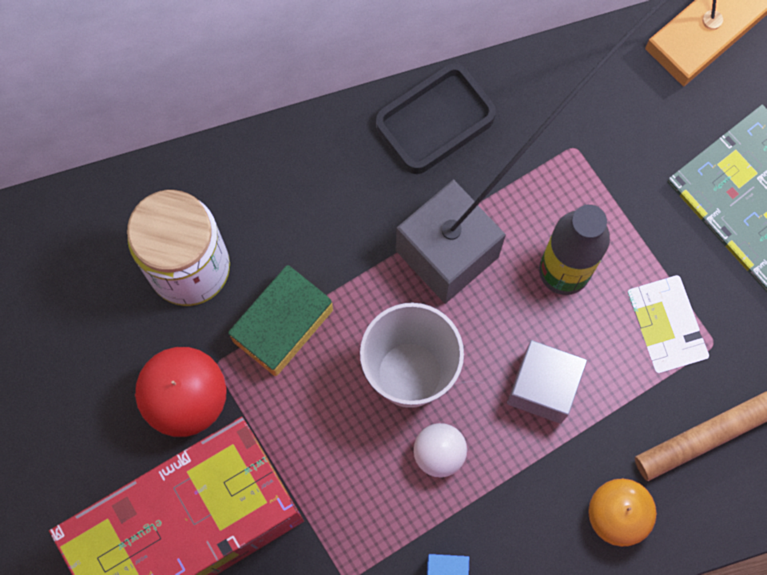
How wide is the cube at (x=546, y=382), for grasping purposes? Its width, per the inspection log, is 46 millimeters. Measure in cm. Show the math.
True size ≈ 4.6 cm (as stated)
So the width is 4.6 cm.
